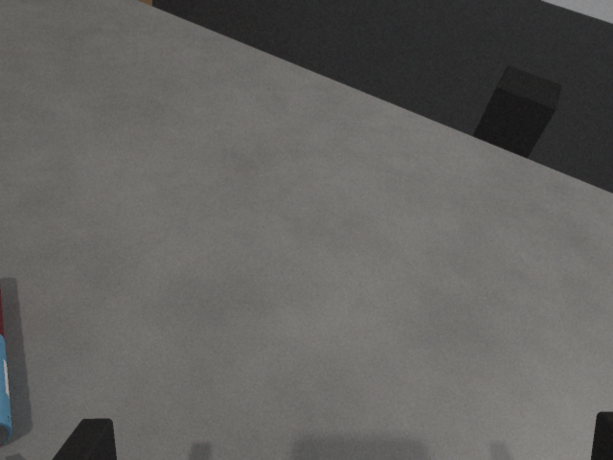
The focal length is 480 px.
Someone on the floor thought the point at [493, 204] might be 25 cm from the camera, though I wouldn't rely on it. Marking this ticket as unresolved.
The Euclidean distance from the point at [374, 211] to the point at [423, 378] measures 11 cm.
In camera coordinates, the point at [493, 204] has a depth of 32 cm.
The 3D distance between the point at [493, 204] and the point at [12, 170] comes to 29 cm.
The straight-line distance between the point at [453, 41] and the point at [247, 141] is 250 cm.
